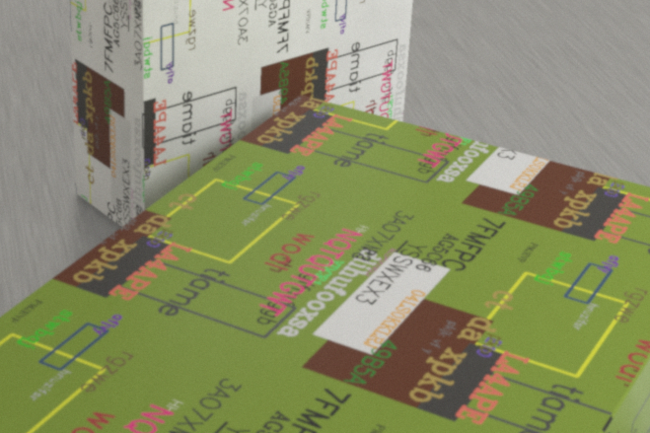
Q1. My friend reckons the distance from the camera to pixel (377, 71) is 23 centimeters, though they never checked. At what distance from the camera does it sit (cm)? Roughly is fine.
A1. Around 74 centimeters.

